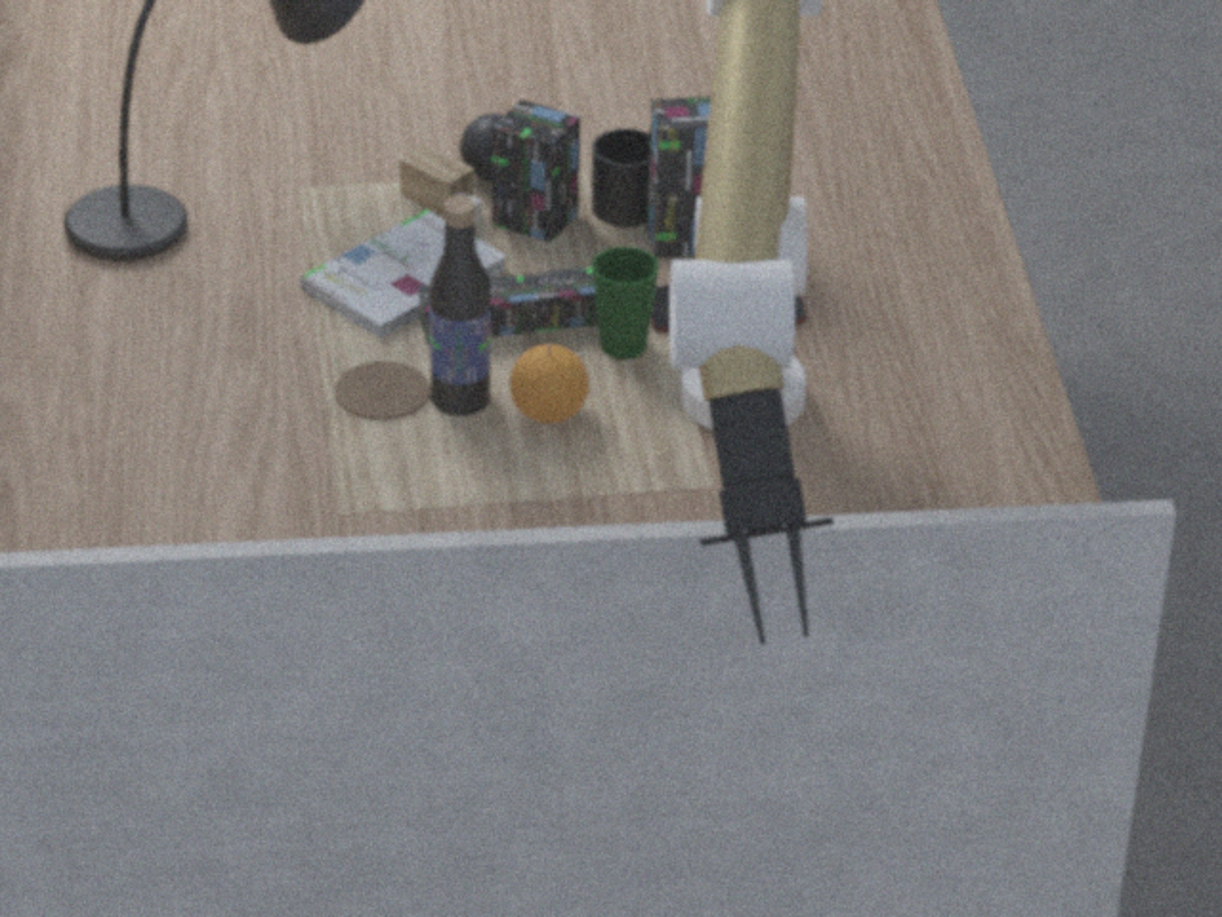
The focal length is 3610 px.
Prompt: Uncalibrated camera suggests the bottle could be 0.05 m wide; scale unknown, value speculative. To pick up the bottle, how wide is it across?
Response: around 0.06 m

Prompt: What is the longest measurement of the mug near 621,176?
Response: around 0.11 m

